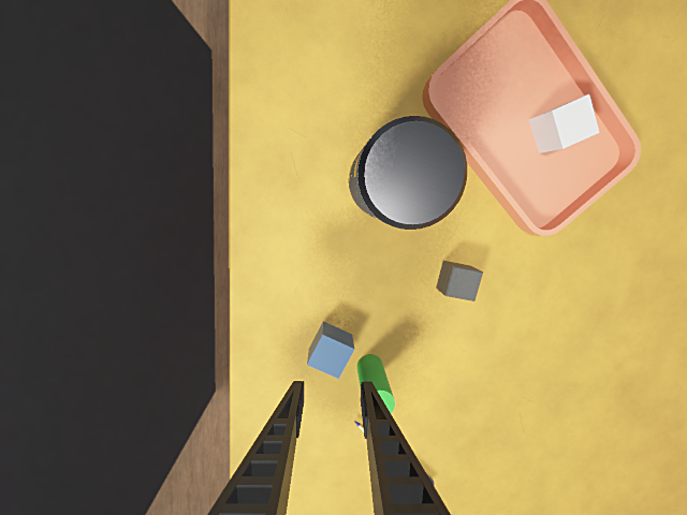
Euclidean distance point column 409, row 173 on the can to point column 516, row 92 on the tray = 18.3 centimetres
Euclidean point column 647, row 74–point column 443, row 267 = 26.6 centimetres
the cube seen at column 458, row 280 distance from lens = 31.6 centimetres
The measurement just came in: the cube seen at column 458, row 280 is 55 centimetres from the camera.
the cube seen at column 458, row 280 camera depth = 55 centimetres
